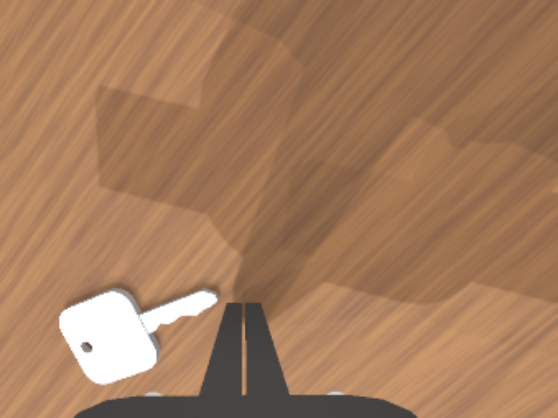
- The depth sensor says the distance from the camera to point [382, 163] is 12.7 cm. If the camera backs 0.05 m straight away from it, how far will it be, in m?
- 0.177 m
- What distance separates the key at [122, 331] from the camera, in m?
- 0.147 m
